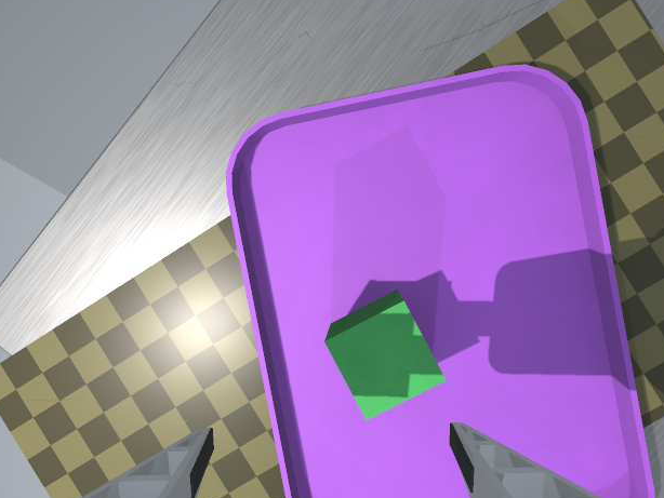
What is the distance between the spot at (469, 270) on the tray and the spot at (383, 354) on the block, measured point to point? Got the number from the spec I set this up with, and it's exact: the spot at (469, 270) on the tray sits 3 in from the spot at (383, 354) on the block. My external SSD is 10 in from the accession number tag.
It comes to 3 in.

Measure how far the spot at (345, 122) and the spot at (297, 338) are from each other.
It comes to 5 in.

